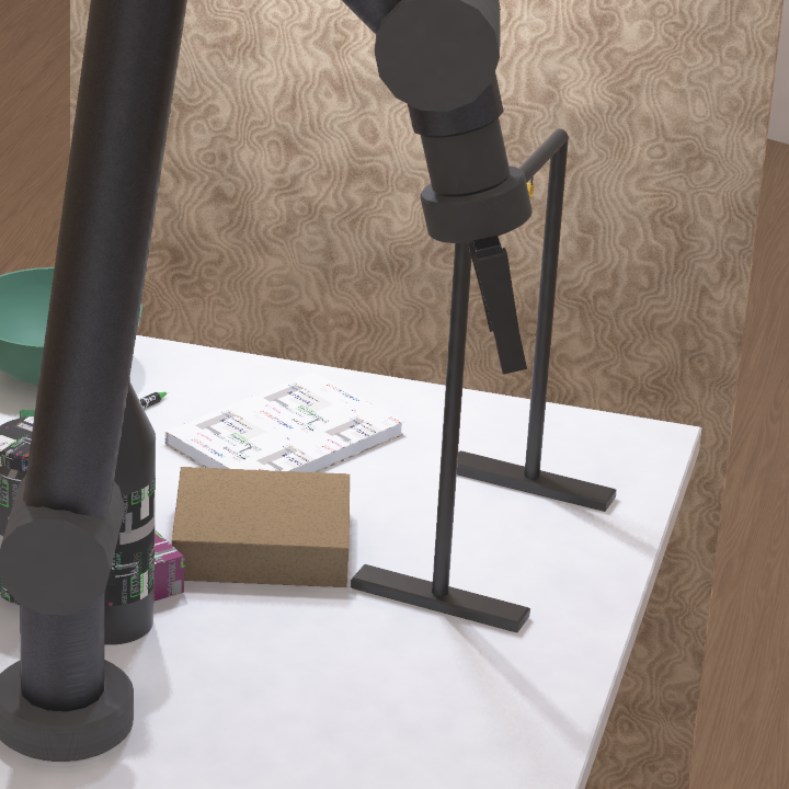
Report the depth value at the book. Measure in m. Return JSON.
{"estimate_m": 2.85}
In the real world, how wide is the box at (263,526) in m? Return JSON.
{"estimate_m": 0.16}
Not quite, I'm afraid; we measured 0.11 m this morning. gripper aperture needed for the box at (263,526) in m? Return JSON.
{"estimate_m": 0.11}
